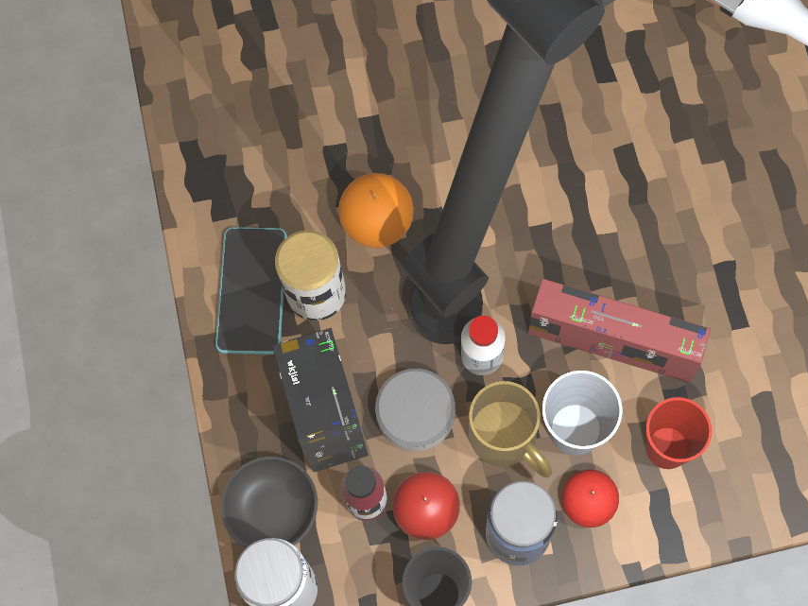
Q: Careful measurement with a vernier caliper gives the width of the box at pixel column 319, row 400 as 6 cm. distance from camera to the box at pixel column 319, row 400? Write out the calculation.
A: True size = 6.0 cm (given)
Edges: (289, 409), (350, 391)
Size in pixels = √((350 − 289)² + (409 − 391)²) = 64 px
Focal length ≈ 1530 px
Depth = focal length × true size ÷ size in pixels = 1530 × 6.0 ÷ 64 = 143.4 cm
